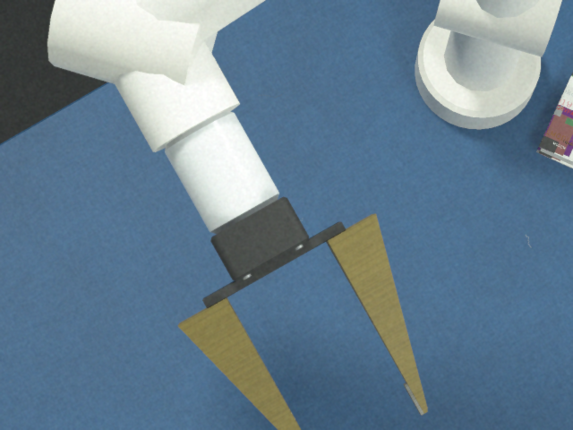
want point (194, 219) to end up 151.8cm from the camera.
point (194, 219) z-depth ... 128.4cm.
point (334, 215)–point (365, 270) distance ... 36.4cm.
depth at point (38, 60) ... 177cm.
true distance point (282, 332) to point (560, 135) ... 27.6cm.
